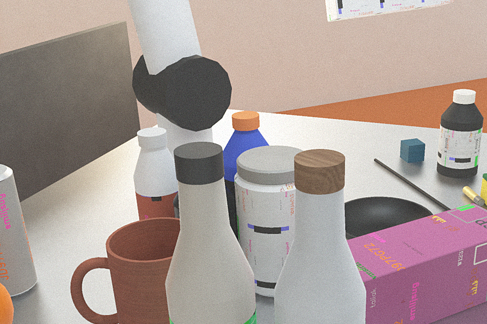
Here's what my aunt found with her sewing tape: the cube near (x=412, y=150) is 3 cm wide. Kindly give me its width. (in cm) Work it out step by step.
Actual span ≈ 3.0 cm (from the question)
No estimate is needed, so the answer is 3.0 cm.
